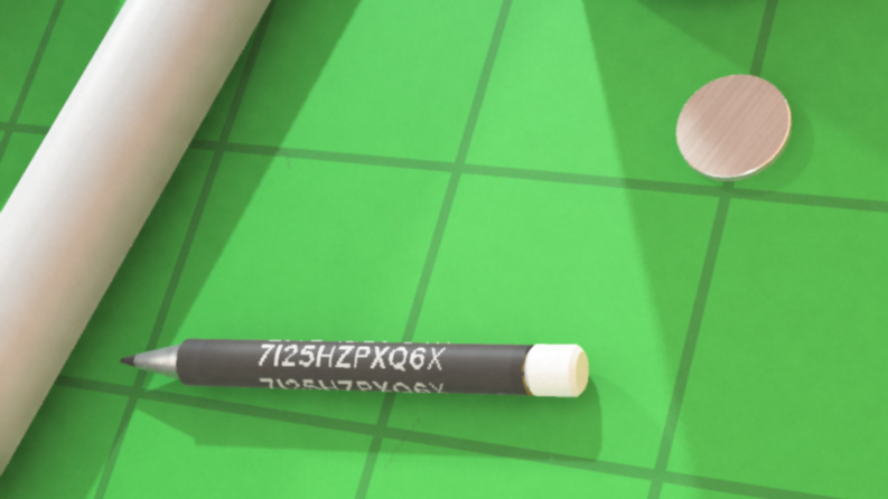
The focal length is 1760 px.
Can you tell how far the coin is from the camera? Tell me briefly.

The coin has a depth from the camera of 12.5 inches.

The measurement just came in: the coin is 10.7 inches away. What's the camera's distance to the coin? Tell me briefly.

The distance from the camera to the coin is 10.7 inches.

